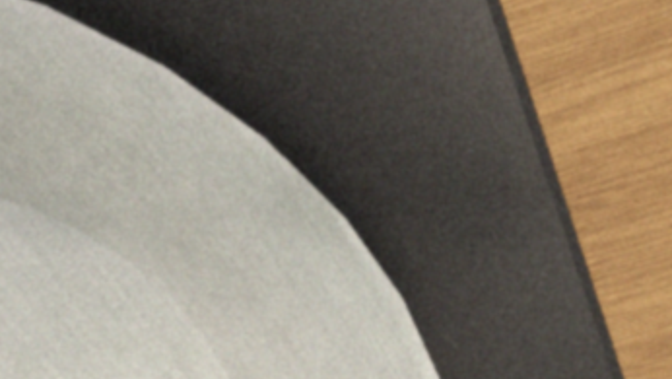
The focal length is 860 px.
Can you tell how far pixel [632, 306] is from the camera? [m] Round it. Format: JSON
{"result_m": 1.08}
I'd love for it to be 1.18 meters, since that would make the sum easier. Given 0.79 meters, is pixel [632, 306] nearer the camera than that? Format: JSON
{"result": false}
